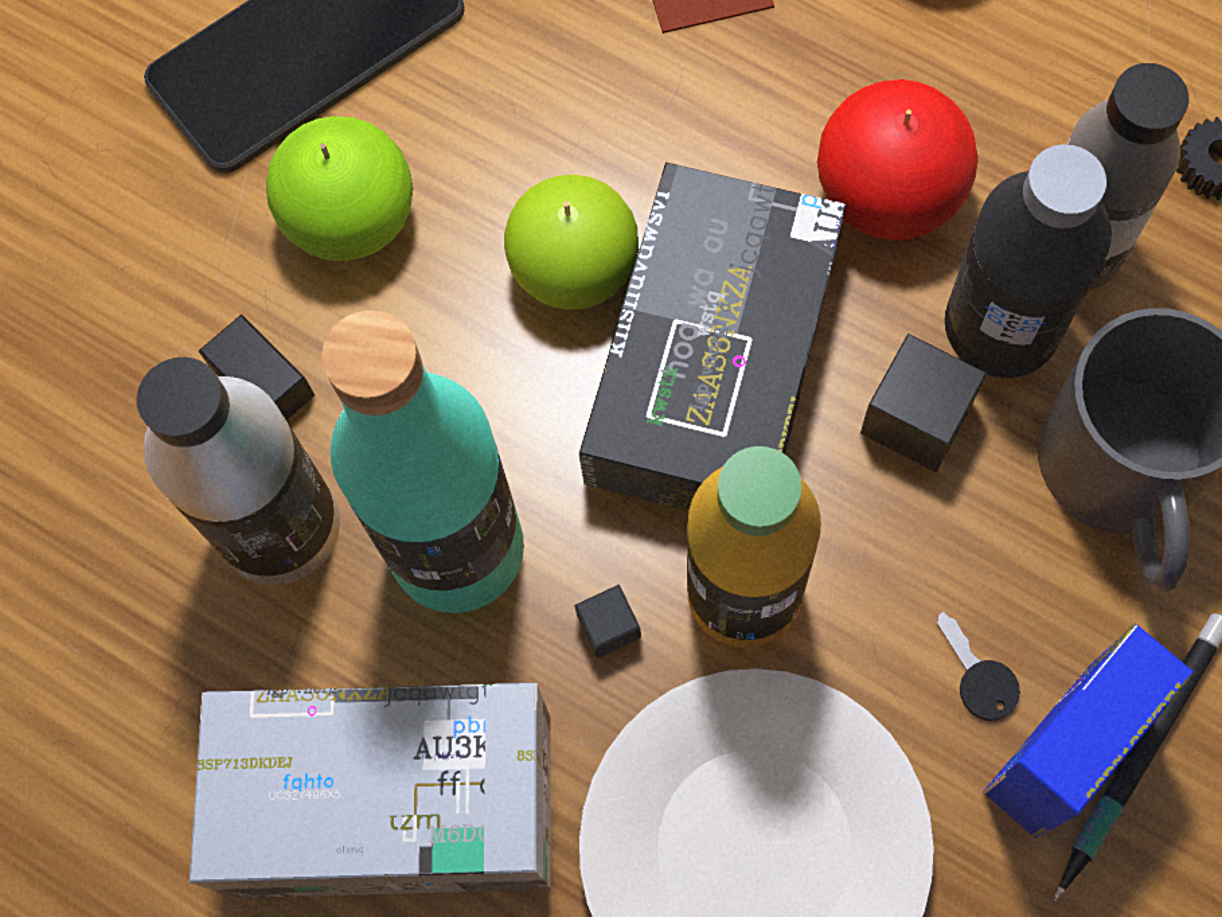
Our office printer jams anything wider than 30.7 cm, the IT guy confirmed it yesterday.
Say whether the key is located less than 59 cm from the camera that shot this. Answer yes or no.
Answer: no
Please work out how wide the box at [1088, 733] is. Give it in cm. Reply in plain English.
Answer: Just about 3.1 cm.
